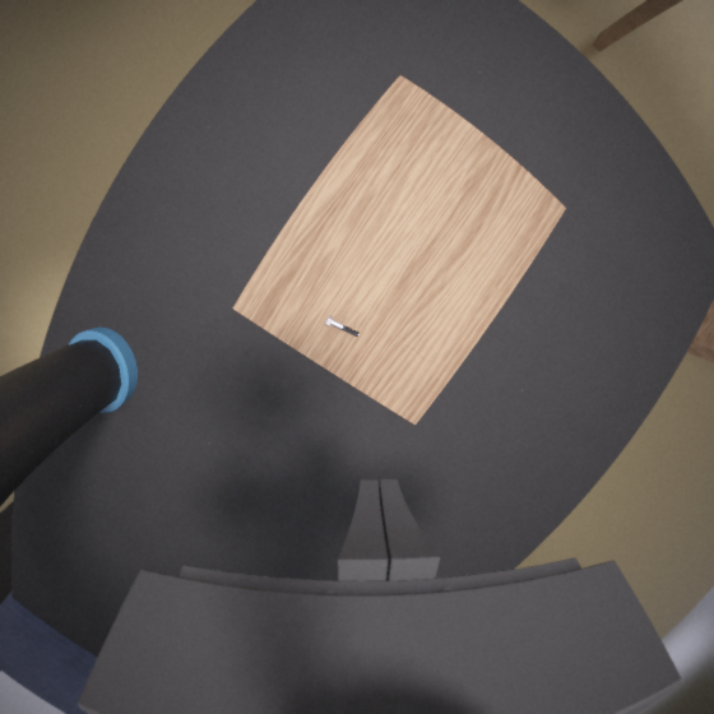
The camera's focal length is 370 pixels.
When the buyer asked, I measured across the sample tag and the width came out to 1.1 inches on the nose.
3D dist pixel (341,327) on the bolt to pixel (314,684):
11.5 inches.
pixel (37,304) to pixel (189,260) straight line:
49.3 inches.
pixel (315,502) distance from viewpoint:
15.5 inches.
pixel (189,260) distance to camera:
12.6 inches.
